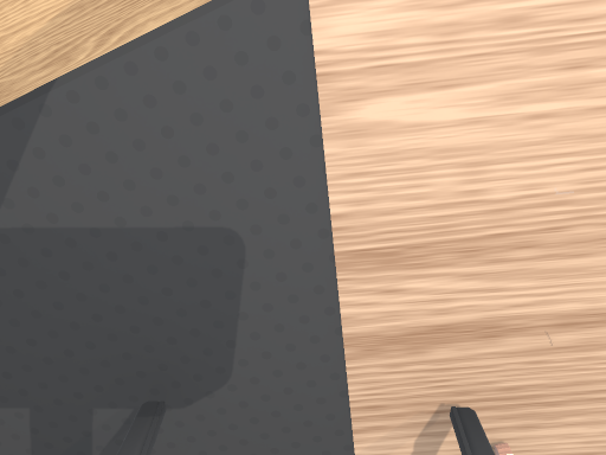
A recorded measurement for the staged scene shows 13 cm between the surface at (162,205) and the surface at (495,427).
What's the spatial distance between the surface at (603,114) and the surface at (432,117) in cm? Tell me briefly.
Going straight from the surface at (603,114) to the surface at (432,117) covers 4 cm.
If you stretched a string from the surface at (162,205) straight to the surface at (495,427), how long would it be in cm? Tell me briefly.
The 3D distance between the surface at (162,205) and the surface at (495,427) comes to 13 cm.
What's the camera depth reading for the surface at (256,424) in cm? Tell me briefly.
Along the camera's viewing axis, the surface at (256,424) is 16.5 cm out.
